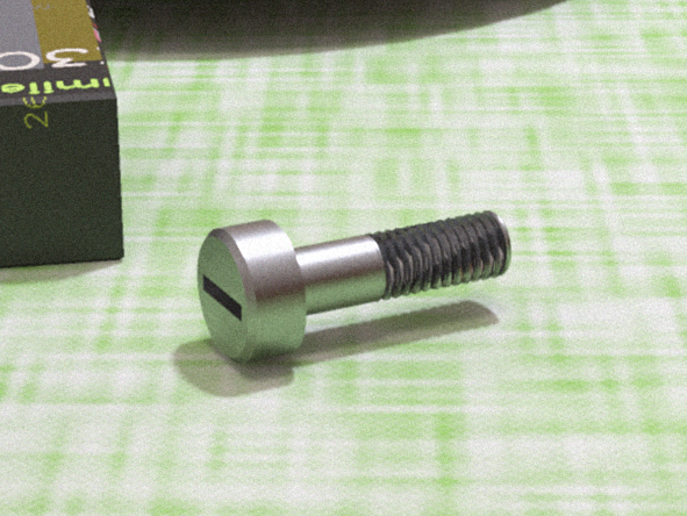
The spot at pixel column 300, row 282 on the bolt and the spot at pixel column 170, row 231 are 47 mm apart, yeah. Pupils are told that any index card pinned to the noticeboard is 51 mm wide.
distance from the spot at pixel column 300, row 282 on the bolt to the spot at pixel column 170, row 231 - 47 mm
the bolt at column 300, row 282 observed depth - 240 mm
